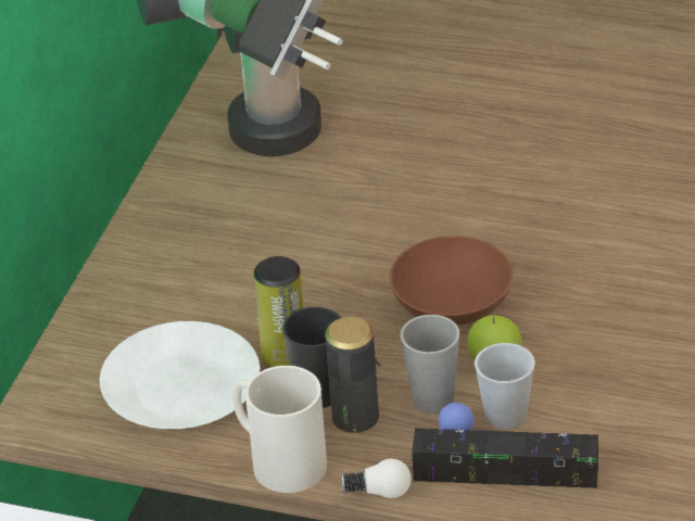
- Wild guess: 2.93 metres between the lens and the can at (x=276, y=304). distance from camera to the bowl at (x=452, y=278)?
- 3.24 metres
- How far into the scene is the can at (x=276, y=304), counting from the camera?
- 3.07 metres
